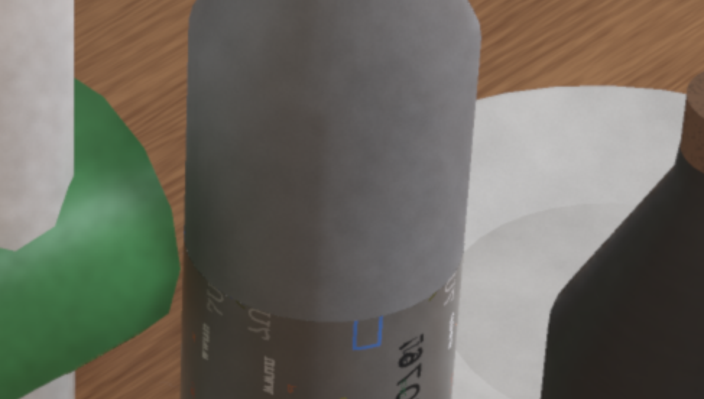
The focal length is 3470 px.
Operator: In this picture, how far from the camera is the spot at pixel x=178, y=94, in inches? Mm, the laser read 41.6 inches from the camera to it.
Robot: 41.6 inches.
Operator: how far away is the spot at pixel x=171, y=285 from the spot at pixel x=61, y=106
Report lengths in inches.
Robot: Approximately 2.4 inches.
